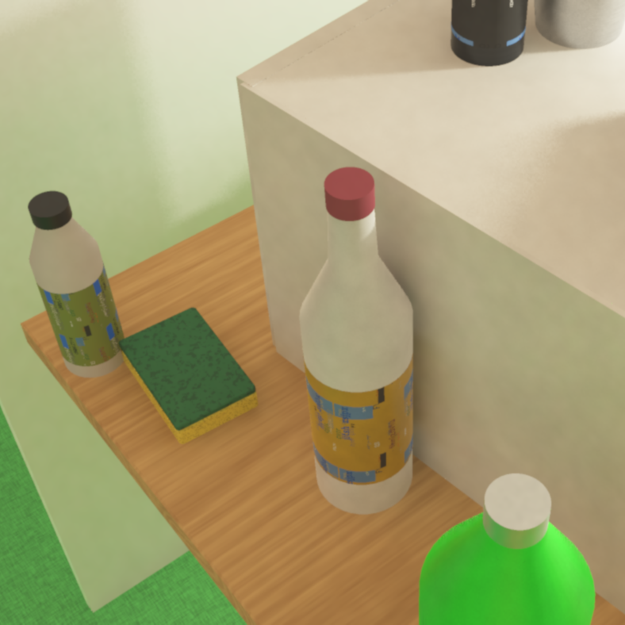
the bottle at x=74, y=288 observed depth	87 centimetres
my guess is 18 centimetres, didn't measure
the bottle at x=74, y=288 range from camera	87 centimetres
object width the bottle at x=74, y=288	5 centimetres
